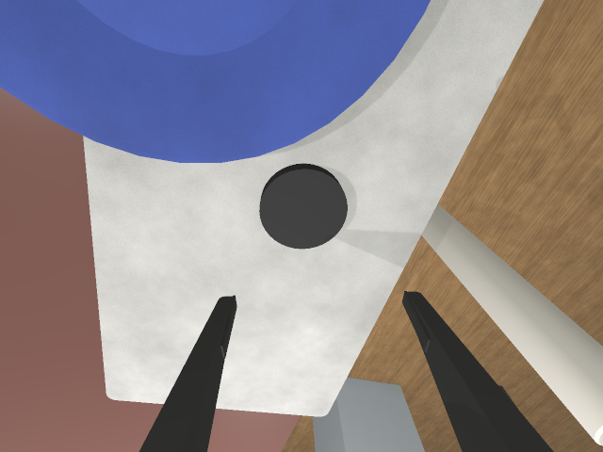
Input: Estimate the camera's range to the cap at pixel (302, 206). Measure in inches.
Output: 7.2 inches.
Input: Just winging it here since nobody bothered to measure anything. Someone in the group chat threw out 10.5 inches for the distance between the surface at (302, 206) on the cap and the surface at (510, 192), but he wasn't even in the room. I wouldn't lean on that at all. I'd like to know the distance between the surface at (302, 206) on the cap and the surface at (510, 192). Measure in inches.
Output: 48.7 inches.
